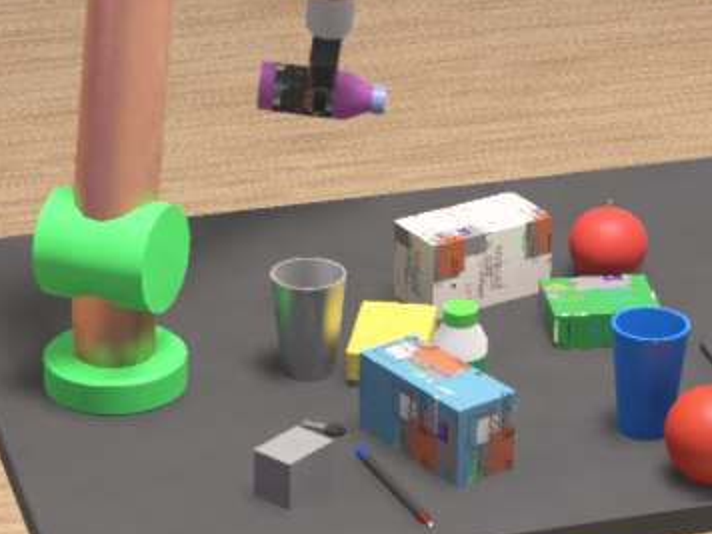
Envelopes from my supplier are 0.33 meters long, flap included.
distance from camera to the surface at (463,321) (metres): 2.35
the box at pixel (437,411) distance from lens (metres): 2.27
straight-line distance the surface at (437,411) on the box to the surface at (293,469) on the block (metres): 0.13
